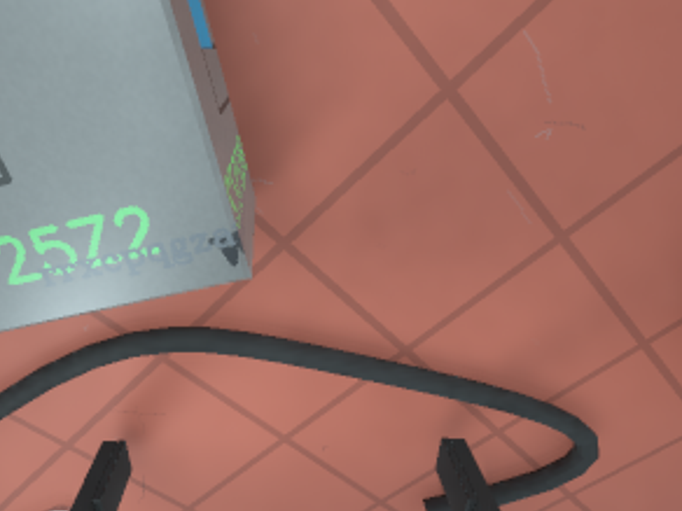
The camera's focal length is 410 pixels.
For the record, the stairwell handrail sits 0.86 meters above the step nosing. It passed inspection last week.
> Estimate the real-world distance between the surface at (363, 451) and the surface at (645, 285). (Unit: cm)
Close to 8.8 cm.
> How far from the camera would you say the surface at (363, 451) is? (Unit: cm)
Roughly 13.1 cm from the viewpoint.
